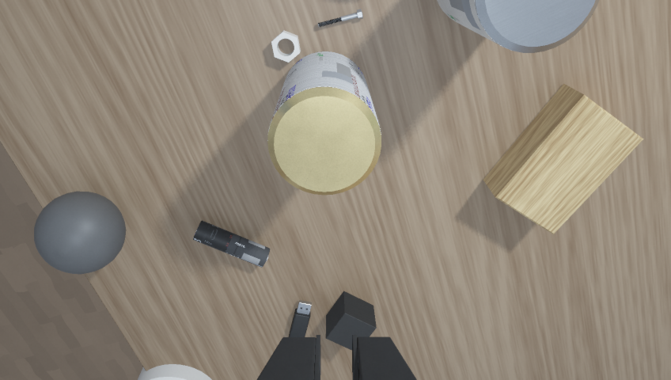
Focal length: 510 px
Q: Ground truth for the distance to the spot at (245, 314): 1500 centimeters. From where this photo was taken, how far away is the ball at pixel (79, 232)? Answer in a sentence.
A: The ball at pixel (79, 232) sits about 38.4 centimeters away.
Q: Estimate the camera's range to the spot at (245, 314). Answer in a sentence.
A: That 1500 centimeters doesn't fit this picture. I'd estimate 49.3 centimeters.
